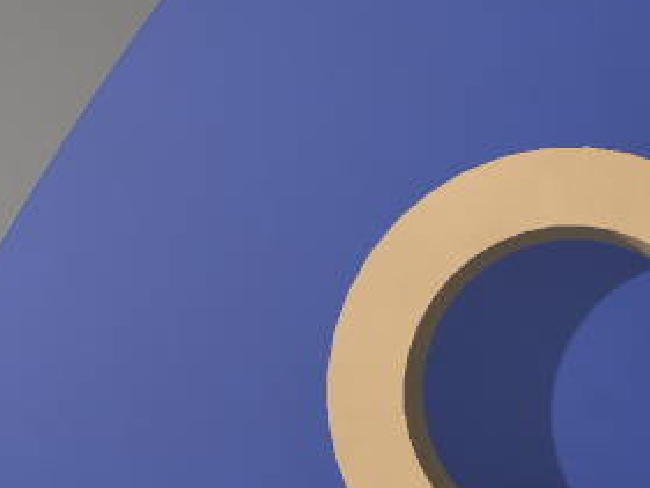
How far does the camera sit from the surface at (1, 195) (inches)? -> Roughly 46.8 in.
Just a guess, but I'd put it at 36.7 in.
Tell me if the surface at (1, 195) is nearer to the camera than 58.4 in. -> Yes.
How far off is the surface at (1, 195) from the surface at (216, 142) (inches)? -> Roughly 39 in.
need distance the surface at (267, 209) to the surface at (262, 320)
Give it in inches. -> Roughly 1.1 in.
